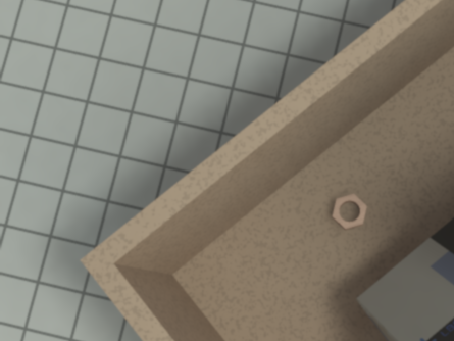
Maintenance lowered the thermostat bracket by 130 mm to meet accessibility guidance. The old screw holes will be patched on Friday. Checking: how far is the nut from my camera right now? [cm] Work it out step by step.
Actual size ≈ 1.8 cm
Opposite edges: (337, 199), (361, 224)
Size in the image = √((361 − 337)² + (224 − 199)²) = 35 px
Focal length ≈ 850 px
Depth = focal length × actual size ÷ size in the image = 850 × 1.8 ÷ 35 = 43.7 cm
